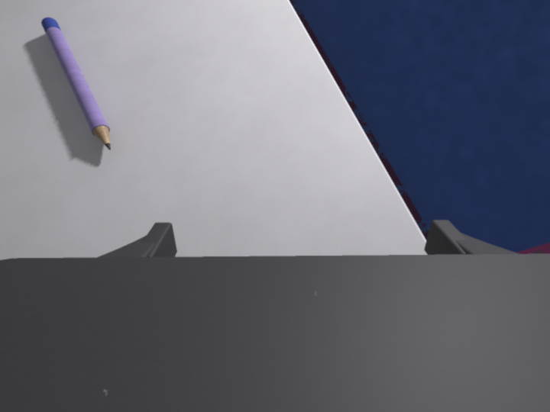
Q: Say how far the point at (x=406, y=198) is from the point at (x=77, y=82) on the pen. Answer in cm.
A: 81.9
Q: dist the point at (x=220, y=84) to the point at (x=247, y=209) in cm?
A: 9.3
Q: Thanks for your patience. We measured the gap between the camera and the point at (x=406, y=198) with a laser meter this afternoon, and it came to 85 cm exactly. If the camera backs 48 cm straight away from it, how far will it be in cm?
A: 133
